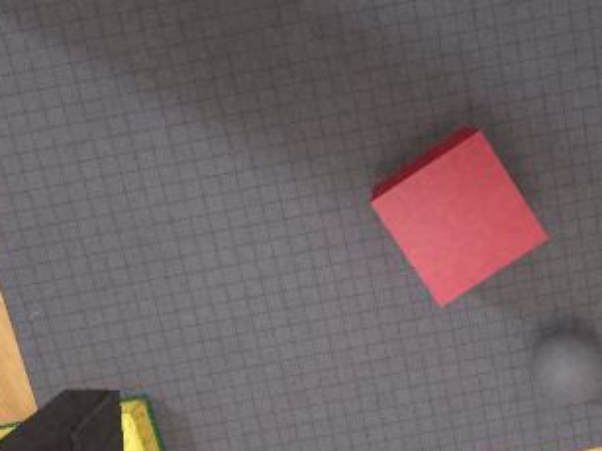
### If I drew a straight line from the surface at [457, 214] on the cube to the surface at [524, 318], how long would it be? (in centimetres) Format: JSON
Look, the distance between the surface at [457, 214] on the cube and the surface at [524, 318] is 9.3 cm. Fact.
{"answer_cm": 9.3}

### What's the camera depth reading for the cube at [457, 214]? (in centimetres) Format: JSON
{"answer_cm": 25.6}

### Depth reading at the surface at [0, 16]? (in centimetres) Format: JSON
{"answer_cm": 32.2}

